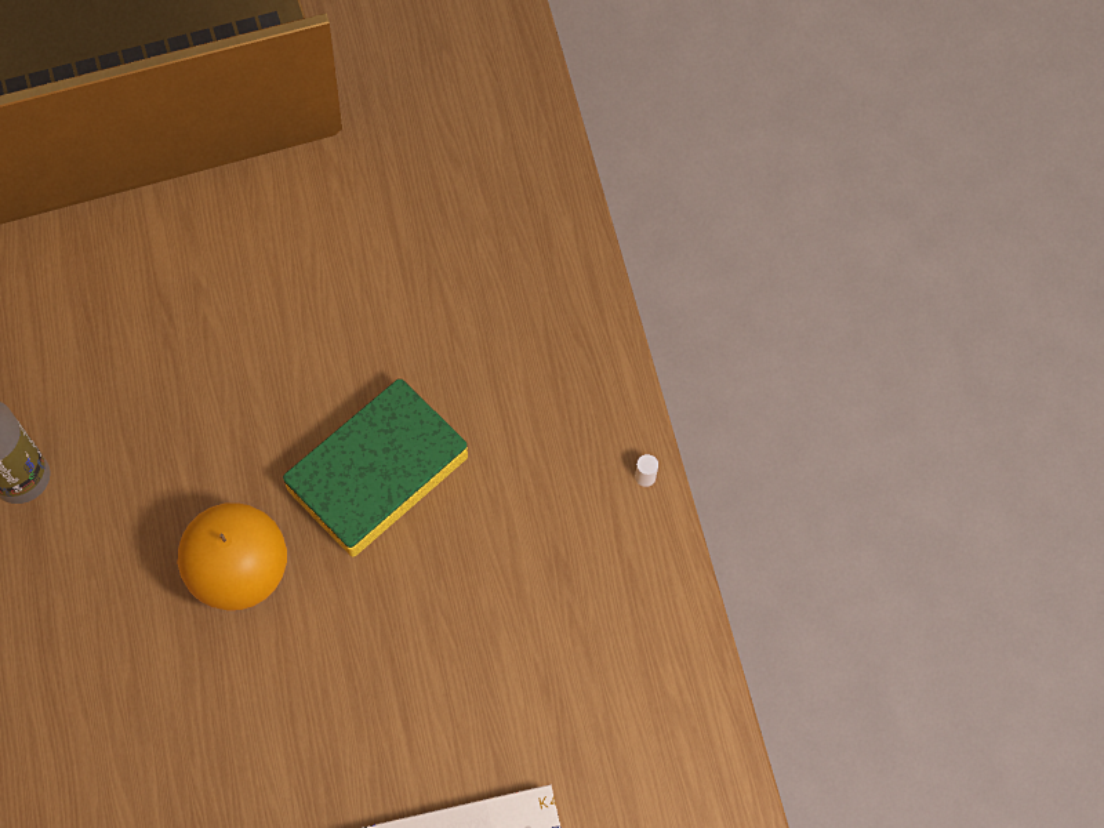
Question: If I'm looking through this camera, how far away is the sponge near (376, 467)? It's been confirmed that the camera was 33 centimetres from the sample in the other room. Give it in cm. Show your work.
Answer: Actual size: about 11.7 cm
Opposite edges: (315, 519), (436, 413)
Apparent size = sqrt((436 - 315)^2 + (519 - 413)^2) = 161 px
Focal length: about 1620 px
Distance from the camera = focal length * actual size / apparent size = 1620 * 11.7 / 161 = 117.7 cm
